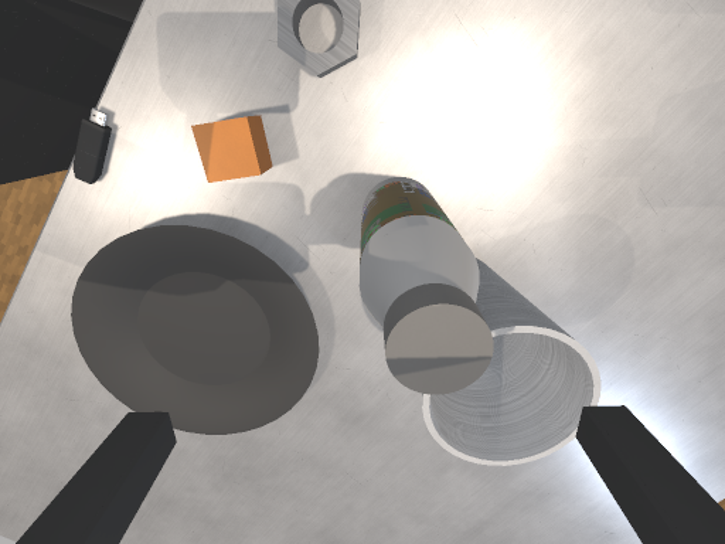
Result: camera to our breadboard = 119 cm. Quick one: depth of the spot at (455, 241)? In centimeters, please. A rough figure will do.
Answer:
14 cm
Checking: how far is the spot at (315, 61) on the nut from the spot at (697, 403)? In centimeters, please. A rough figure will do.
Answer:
36 cm
